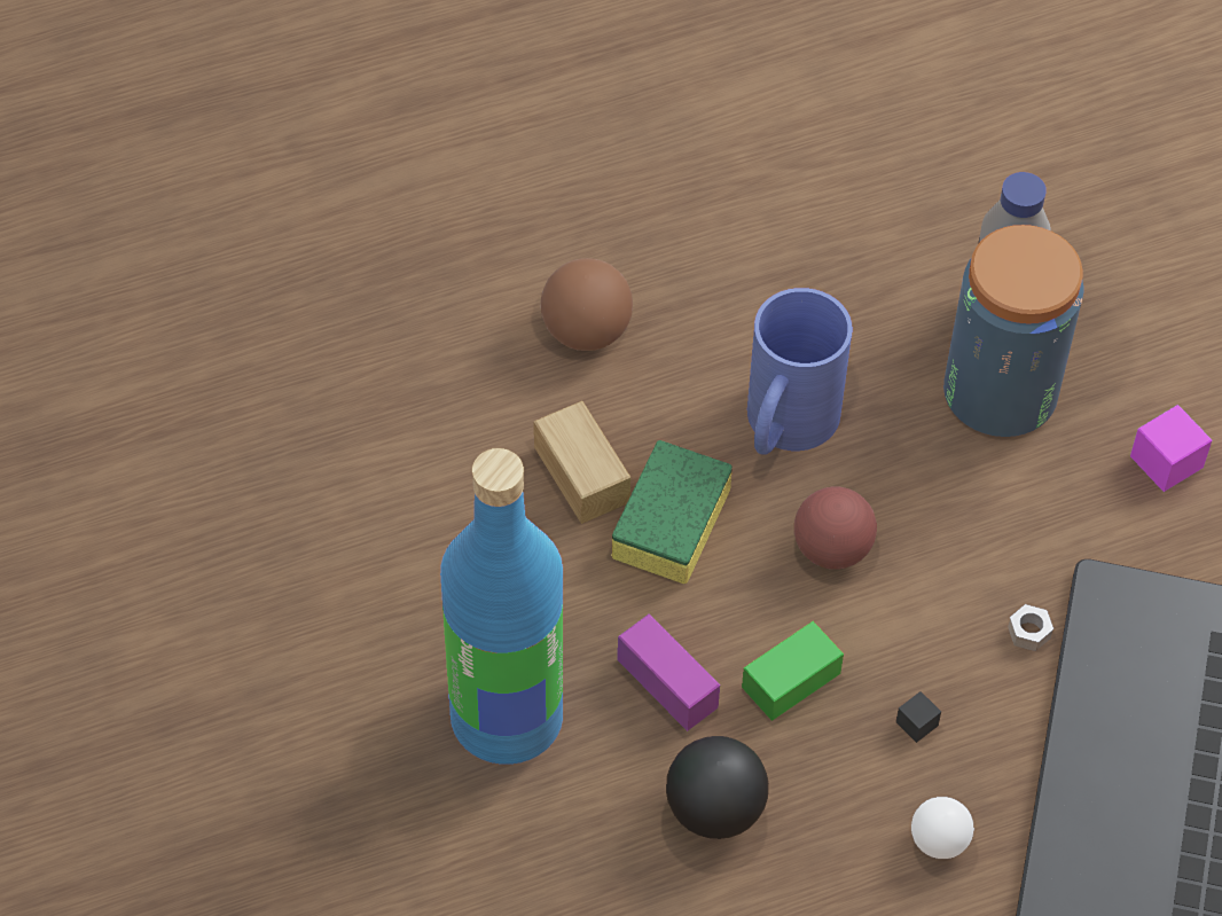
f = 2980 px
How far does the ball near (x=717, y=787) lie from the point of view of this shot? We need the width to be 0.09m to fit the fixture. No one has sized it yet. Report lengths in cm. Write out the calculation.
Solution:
Actual size ~ 6.5 cm
Opposite edges: (666, 787), (768, 787)
Apparent size = 768 - 666 = 102 px
Depth = focal length * actual size / apparent size = 2980 * 6.5 / 102 = 189.9 cm
